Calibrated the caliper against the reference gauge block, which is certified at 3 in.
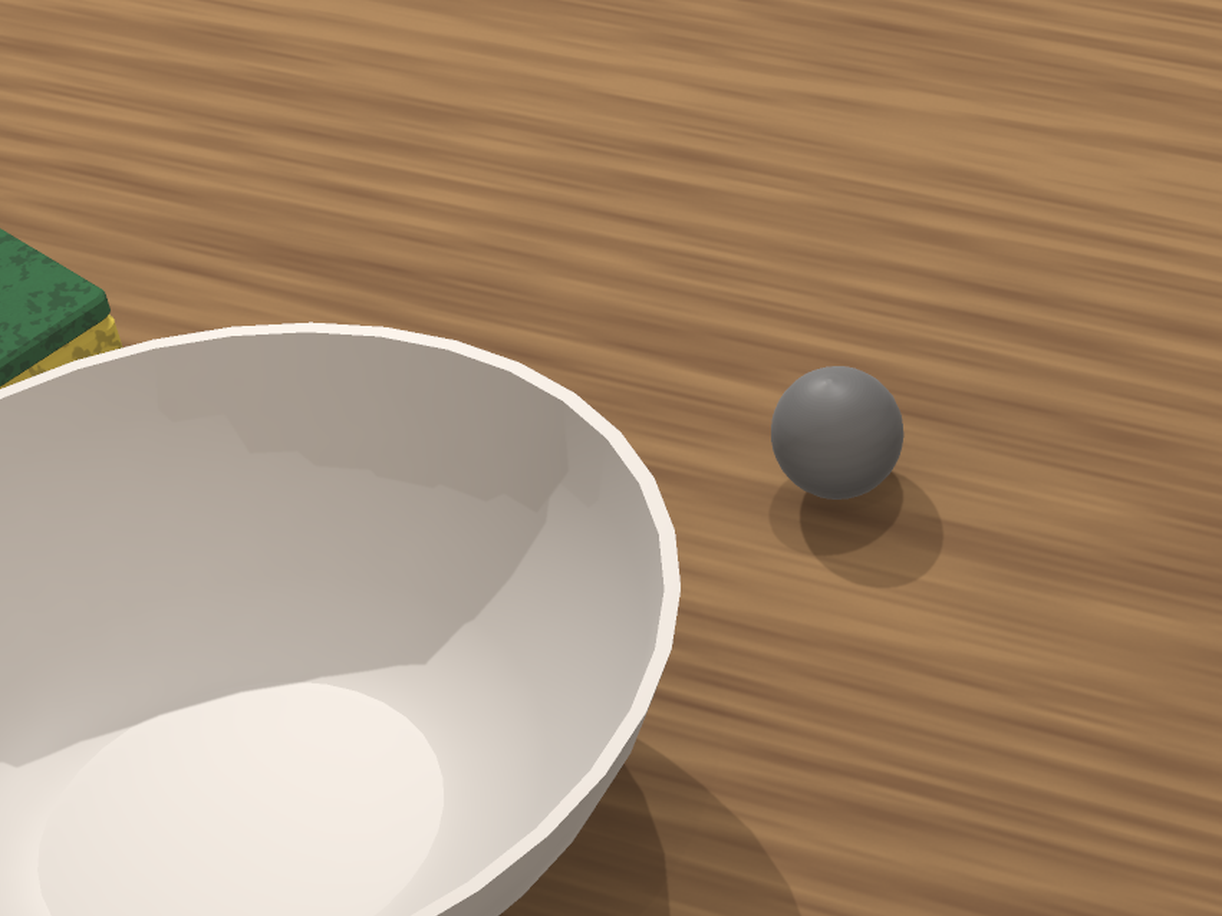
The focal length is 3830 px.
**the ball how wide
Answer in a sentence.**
The span of the ball from edge to edge is 1 in.

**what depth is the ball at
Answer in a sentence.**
In camera coordinates, the ball has a depth of 30 in.

